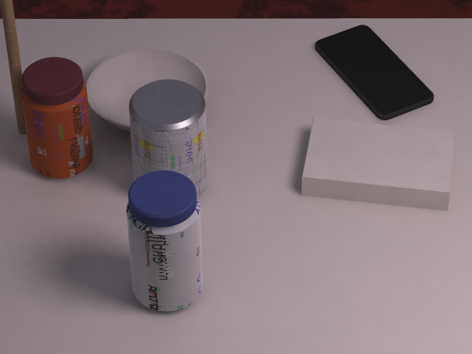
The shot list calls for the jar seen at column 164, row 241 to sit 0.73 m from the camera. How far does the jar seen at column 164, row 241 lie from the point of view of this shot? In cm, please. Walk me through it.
Physical span ~ 13.7 cm
Opposite edges: (160, 170), (169, 311)
Apparent span = sqrt((169 - 160)**2 + (311 - 170)**2) = 141 px
Focal length ~ 1620 px
Distance from the camera = focal length * physical span / apparent span = 1620 * 13.7 / 141 = 157.4 cm
